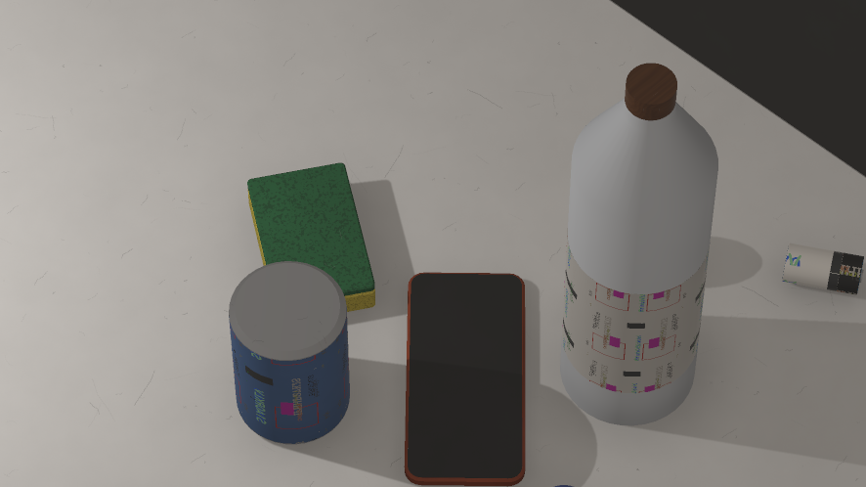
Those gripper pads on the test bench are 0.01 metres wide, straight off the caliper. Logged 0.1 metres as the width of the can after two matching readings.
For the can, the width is 0.1 metres.
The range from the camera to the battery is 3.31 metres.
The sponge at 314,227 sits 3.33 metres from the camera.
